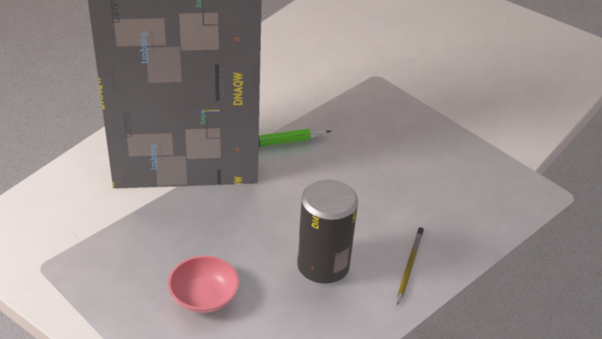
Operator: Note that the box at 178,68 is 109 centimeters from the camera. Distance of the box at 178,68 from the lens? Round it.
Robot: 109 centimeters
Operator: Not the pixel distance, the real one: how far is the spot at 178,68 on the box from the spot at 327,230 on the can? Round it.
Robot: 27 centimeters
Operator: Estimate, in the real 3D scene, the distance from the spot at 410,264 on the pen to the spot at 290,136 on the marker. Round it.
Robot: 28 centimeters
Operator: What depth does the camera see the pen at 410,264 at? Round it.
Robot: 112 centimeters
